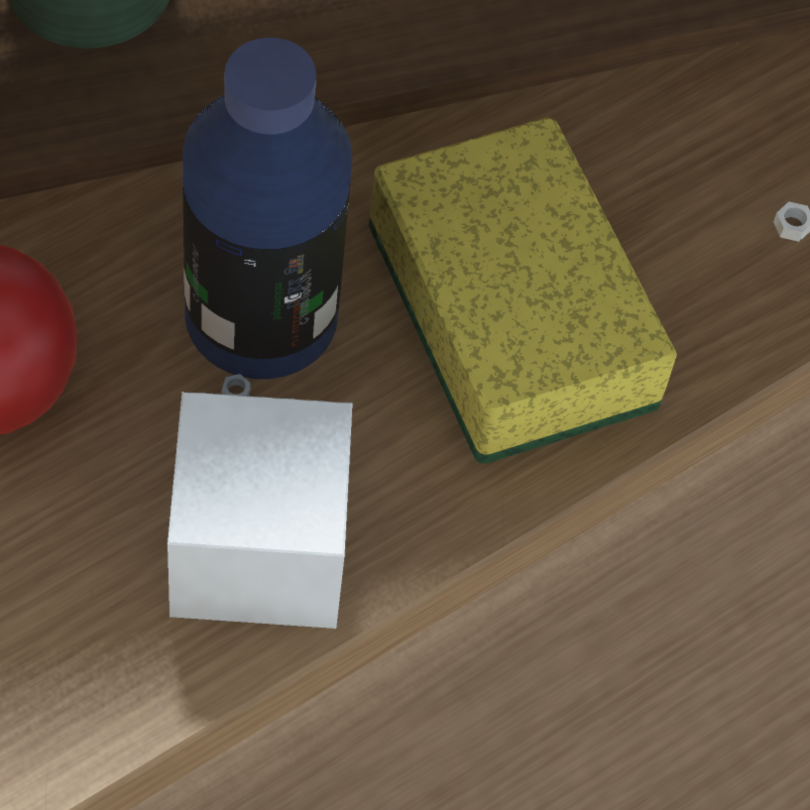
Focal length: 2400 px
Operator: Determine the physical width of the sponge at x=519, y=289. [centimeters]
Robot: 8.1
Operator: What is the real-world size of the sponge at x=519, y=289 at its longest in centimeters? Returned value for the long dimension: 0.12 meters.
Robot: 12
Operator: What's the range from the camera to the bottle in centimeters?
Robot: 81.1
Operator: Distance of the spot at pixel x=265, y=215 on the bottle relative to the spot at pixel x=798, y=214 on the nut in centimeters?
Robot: 24.7
